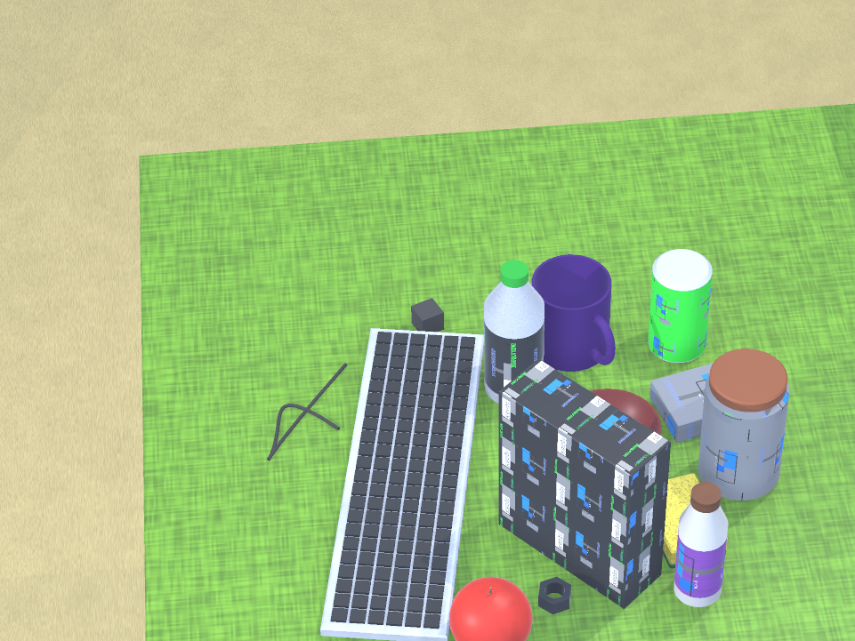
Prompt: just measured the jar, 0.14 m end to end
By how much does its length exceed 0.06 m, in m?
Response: 0.08 m.

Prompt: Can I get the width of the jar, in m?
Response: 0.07 m.

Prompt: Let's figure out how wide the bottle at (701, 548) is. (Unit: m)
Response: 0.04 m.

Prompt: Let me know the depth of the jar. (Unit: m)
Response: 2.16 m.

